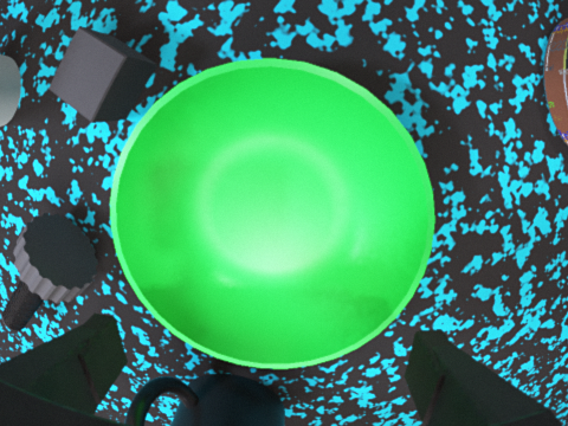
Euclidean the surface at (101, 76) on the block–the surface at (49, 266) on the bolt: 95 mm.
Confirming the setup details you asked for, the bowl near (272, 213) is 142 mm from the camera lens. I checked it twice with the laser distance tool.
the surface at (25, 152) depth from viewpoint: 143 mm.
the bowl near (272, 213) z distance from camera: 142 mm.
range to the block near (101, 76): 103 mm.
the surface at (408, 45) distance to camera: 120 mm.
